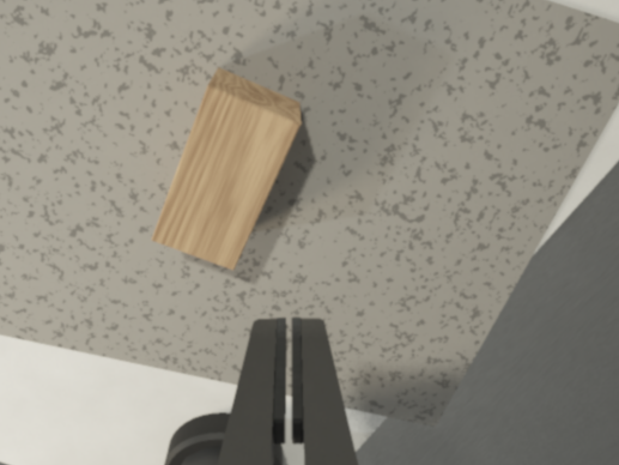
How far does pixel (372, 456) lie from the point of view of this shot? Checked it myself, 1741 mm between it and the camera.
1741 mm
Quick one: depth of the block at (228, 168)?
261 mm
